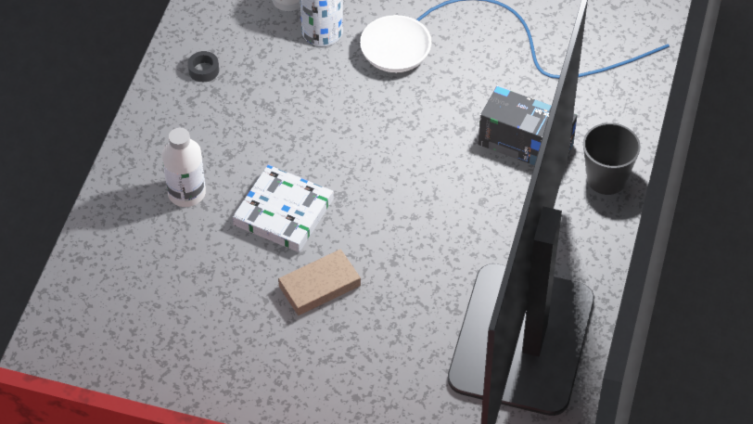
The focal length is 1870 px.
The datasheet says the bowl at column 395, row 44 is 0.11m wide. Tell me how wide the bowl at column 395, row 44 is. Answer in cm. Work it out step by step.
Actual size ≈ 11.0 cm, as given
Answer: 11.0 cm
